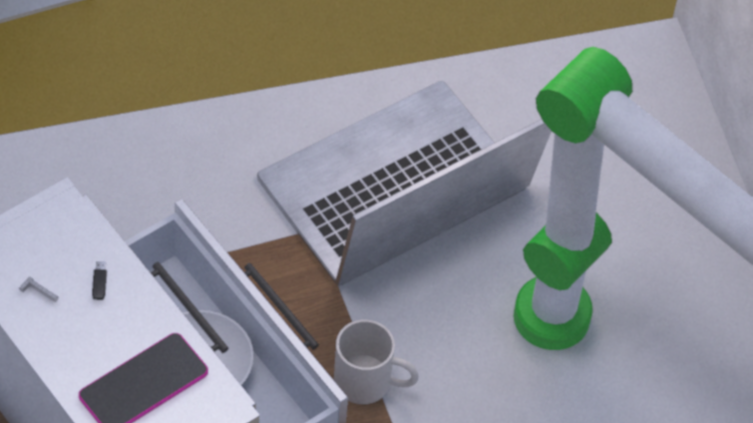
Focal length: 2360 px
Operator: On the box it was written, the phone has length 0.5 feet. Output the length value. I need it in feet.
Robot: 0.5 feet
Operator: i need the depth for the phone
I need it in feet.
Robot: approx. 9.6 feet
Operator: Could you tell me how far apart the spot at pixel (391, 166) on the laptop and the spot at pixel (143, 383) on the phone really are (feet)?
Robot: approx. 2.3 feet
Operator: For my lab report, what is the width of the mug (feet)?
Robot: approx. 0.3 feet
